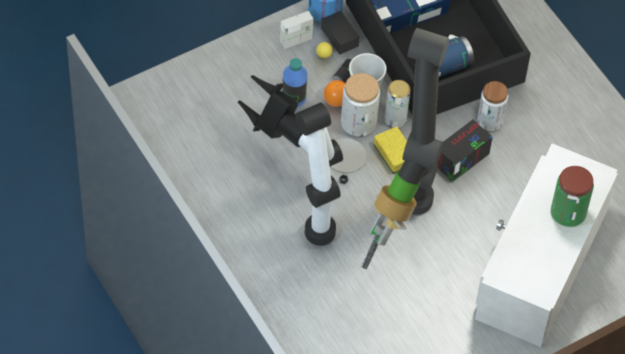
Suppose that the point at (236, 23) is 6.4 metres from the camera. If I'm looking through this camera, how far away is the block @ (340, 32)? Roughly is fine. 5.4 metres.
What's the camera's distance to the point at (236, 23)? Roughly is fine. 6.4 metres.
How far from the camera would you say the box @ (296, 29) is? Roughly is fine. 5.4 metres.
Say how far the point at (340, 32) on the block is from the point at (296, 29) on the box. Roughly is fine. 0.1 metres.
